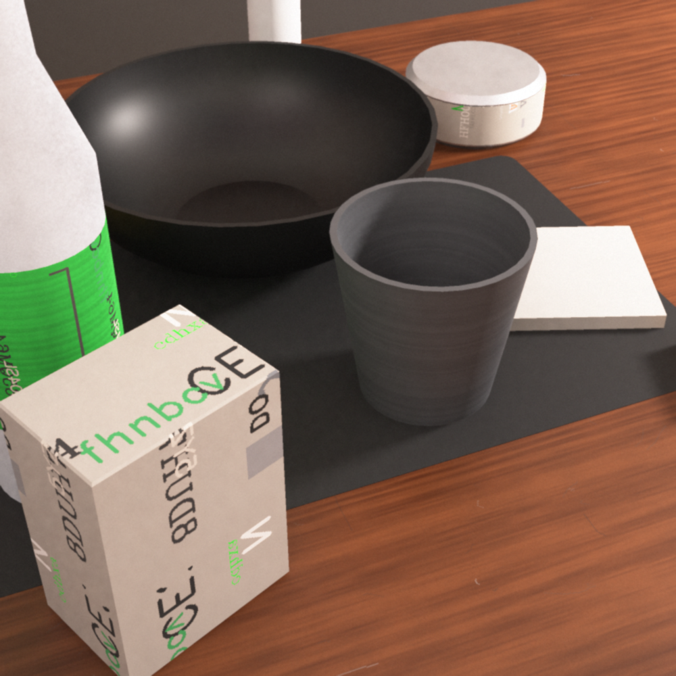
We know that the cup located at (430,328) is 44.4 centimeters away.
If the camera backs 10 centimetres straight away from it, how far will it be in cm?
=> 54.4 centimetres
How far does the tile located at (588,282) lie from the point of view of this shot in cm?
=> about 55.8 centimetres
